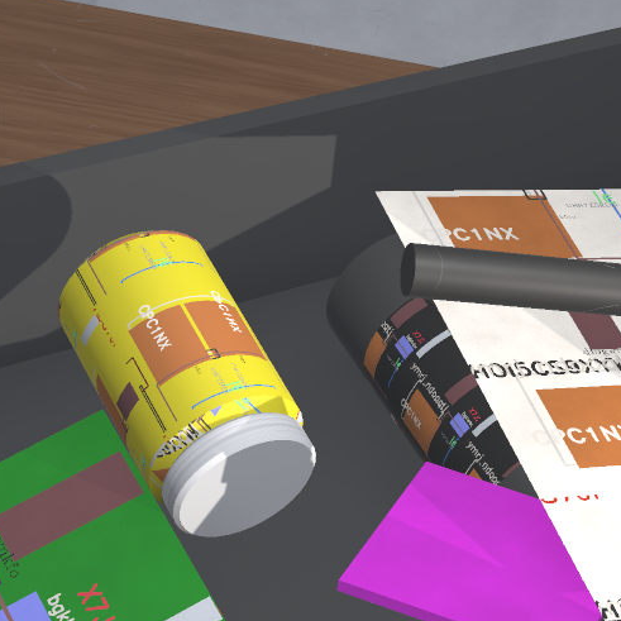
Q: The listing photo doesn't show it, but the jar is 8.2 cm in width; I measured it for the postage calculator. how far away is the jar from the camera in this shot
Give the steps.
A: True span = 8.2 cm (as stated)
Endpoints: (114, 424), (257, 339)
Apparent span = sqrt((257 - 114)^2 + (424 - 339)^2) = 166 px
Focal length: about 2100 px
Distance from the camera = focal length * true span / apparent span = 2100 * 8.2 / 166 = 103.7 cm
